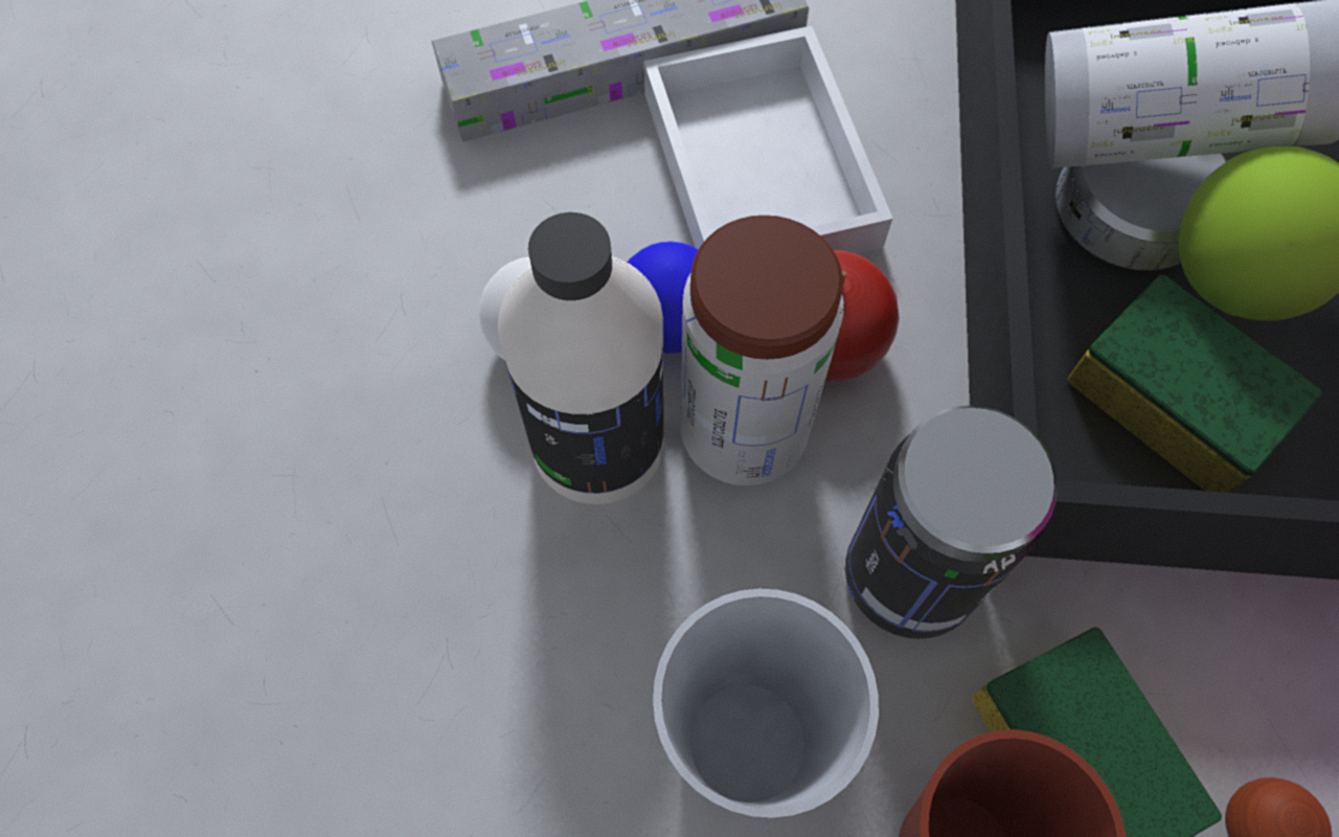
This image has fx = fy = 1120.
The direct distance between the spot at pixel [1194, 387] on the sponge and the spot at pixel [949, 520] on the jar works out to 7.8in.
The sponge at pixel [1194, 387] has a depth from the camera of 21in.
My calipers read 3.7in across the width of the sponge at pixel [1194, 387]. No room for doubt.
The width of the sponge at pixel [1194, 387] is 3.7in.
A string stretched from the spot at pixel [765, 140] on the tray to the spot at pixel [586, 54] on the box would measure 4.4in.
